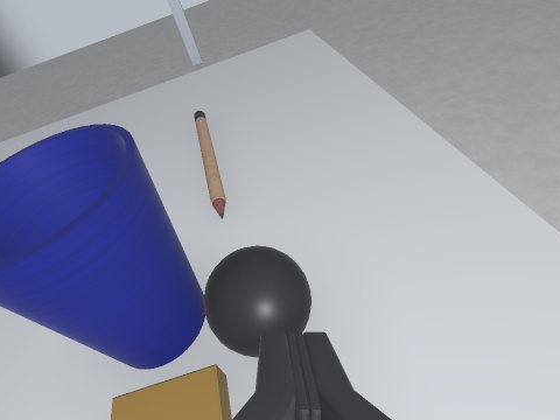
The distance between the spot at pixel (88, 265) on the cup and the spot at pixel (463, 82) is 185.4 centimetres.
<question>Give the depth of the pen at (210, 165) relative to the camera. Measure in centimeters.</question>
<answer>23.5 centimetres</answer>
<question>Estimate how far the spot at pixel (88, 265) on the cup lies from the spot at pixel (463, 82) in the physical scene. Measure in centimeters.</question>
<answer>185.4 centimetres</answer>
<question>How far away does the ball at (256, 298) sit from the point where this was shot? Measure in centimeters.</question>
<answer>11.9 centimetres</answer>
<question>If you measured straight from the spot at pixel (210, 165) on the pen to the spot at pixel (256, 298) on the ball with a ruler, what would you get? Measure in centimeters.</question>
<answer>13.7 centimetres</answer>
